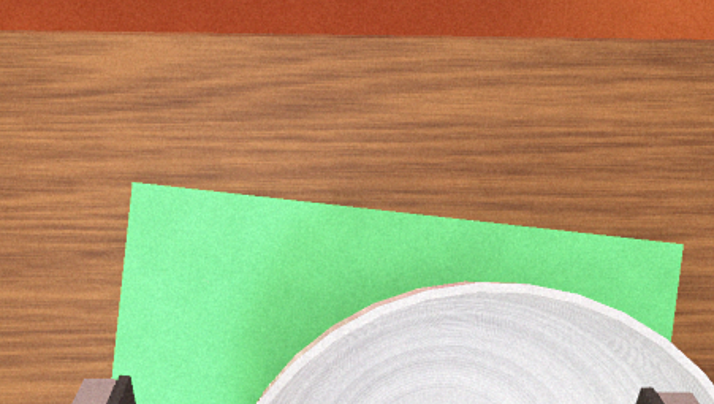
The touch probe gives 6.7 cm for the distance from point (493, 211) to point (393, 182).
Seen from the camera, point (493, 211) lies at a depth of 40.9 cm.
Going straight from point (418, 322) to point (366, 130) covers 12.4 cm.
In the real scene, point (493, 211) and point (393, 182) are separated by 6.7 cm, point to point.
